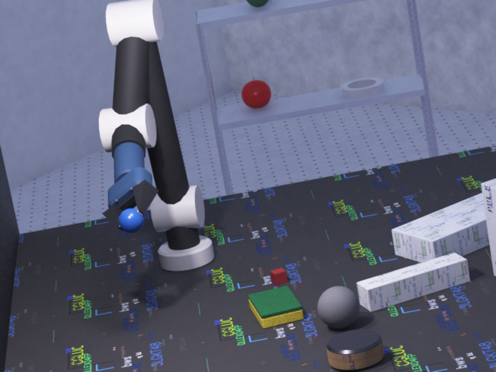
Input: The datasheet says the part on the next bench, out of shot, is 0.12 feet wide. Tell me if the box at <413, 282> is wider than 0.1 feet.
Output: Yes
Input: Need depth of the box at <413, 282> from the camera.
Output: 10.4 feet
